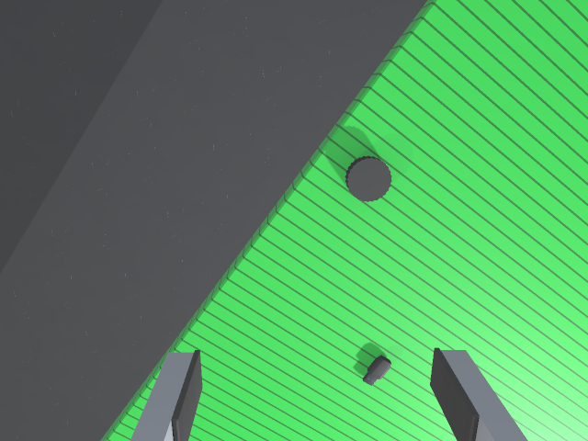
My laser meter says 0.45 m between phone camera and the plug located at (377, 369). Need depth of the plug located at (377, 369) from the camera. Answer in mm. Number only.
450

